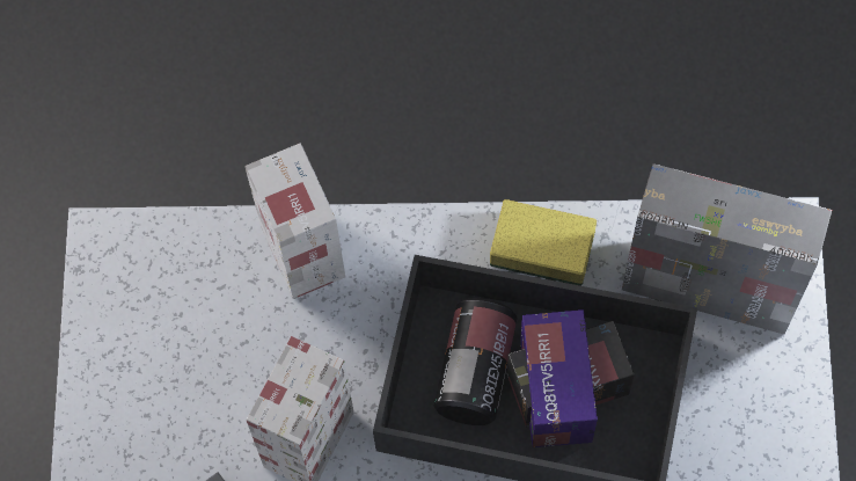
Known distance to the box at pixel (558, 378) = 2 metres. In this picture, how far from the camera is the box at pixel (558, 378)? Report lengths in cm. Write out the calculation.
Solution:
Depth ≈ 200.0 cm (as stated)
So the depth is 200.0 cm.
